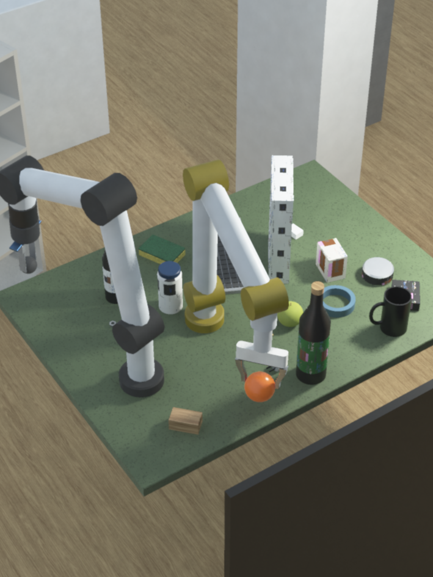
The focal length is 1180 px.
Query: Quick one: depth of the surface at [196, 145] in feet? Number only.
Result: 16.4
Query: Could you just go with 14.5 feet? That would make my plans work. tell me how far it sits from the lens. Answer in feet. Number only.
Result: 16.4
